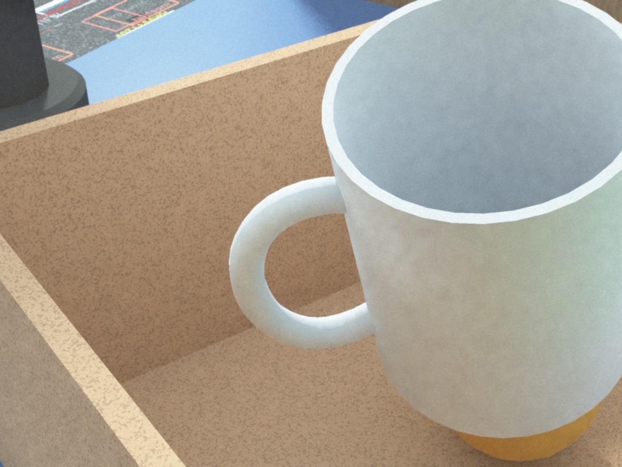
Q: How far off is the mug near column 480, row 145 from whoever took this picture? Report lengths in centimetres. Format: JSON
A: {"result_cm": 35.7}
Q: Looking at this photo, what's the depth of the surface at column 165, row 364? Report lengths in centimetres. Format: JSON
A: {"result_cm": 44.9}
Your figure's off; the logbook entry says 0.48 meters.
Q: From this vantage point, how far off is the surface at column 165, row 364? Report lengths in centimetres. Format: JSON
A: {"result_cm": 48}
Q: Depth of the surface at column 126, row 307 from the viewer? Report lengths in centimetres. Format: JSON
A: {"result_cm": 45.4}
